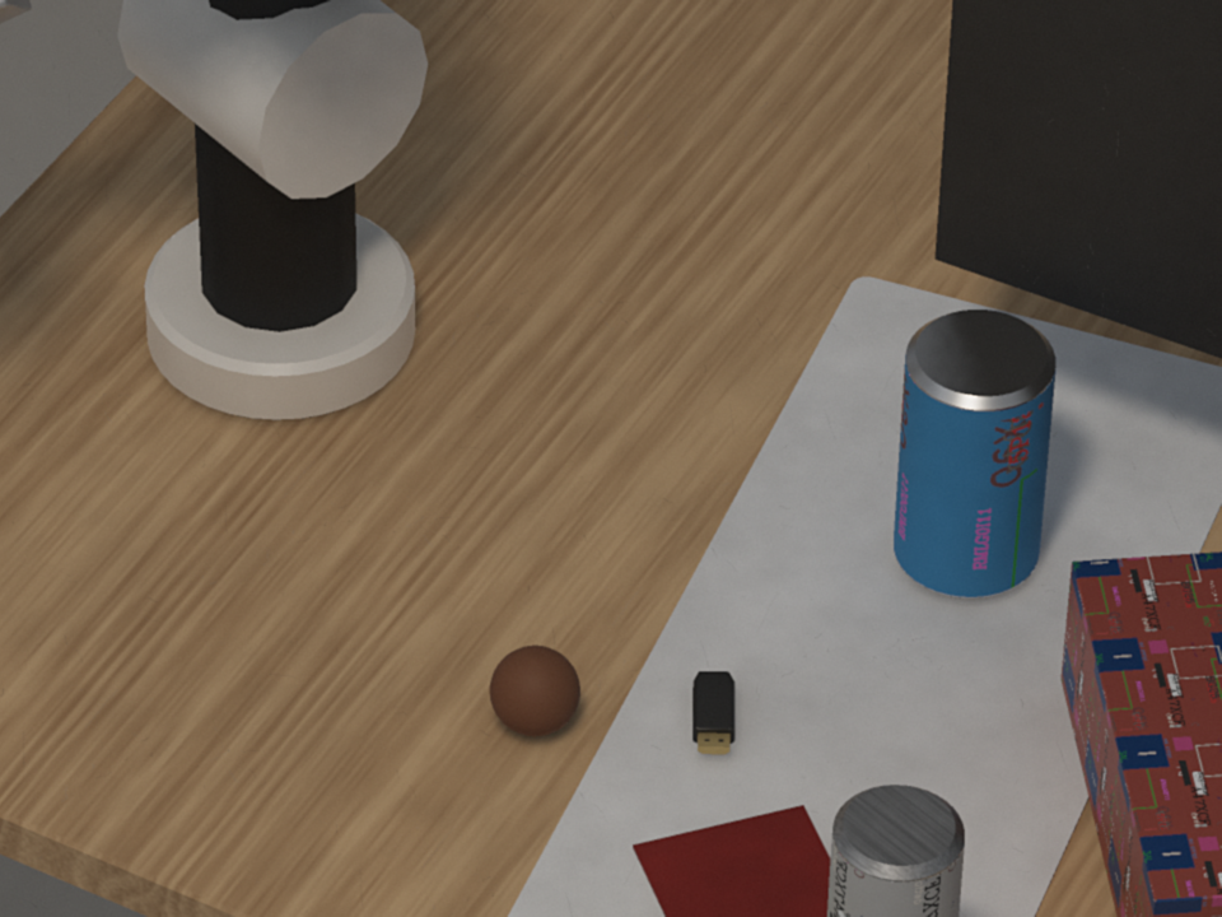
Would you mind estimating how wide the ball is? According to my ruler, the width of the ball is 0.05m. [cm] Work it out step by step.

Actual size = 5.0 cm (from the question)
No estimate is needed, so the answer is 5.0 cm.
